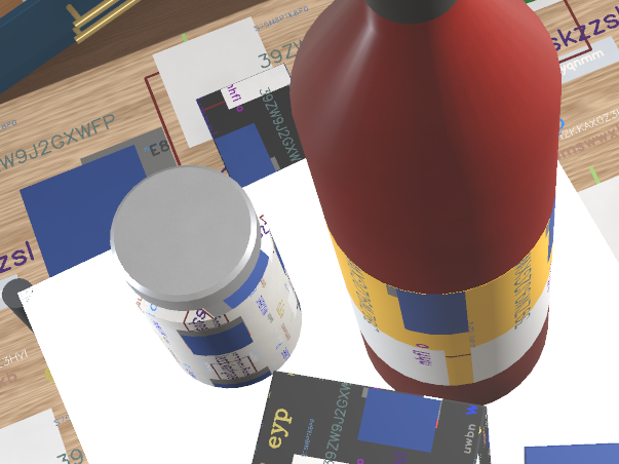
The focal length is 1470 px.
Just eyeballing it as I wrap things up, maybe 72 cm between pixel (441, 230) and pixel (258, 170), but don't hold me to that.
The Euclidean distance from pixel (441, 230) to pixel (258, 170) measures 64.6 cm.
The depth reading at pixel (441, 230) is 47.4 cm.
